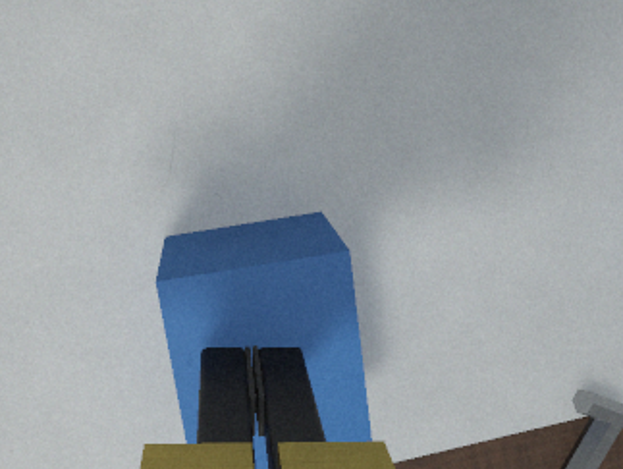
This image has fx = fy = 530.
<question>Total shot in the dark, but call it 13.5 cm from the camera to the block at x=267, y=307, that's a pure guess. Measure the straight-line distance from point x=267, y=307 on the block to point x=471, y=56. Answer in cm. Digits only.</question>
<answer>11.2</answer>
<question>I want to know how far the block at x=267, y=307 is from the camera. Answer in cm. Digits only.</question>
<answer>16.5</answer>
